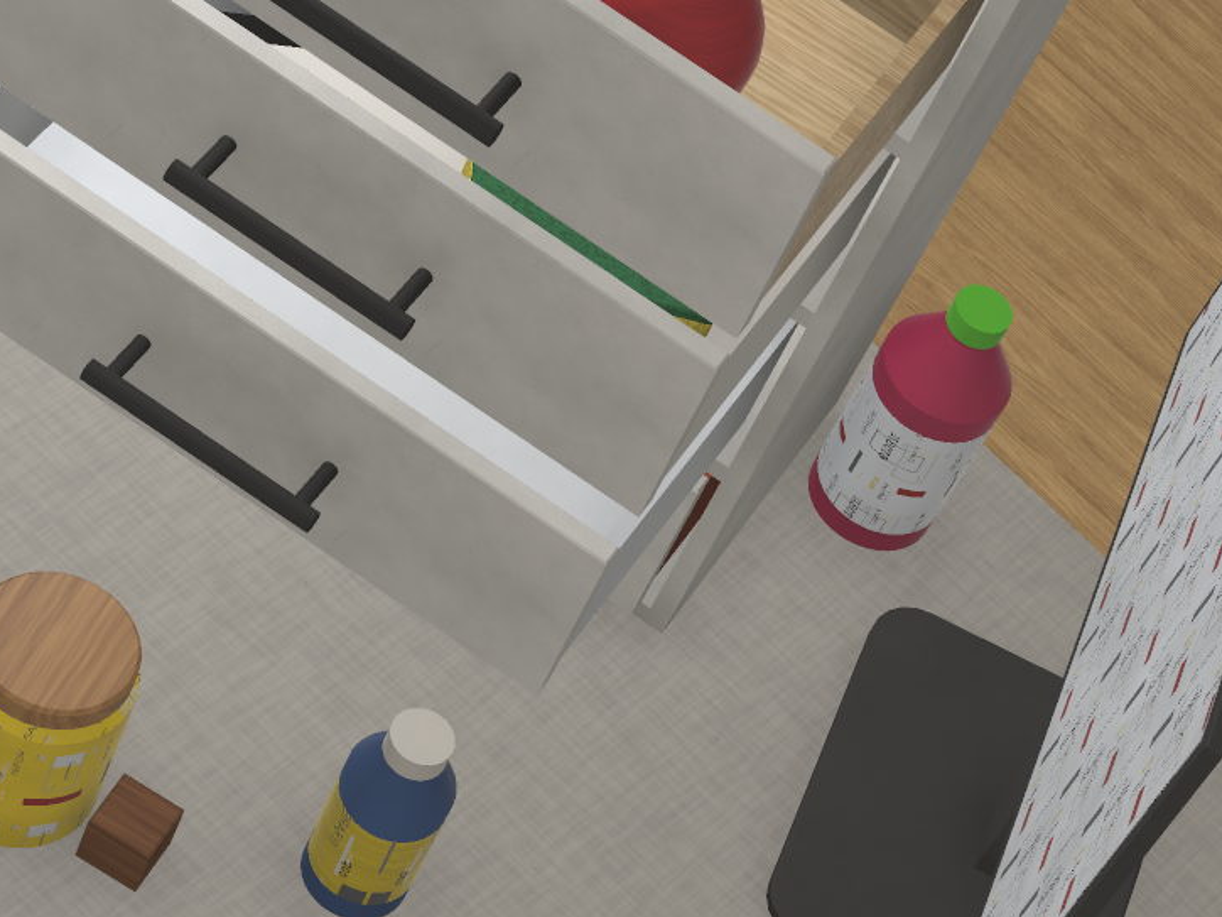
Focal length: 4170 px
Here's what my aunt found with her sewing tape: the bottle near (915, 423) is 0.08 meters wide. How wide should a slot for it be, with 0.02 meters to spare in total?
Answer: 0.1 meters.
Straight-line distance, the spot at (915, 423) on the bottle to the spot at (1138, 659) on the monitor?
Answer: 0.36 meters.
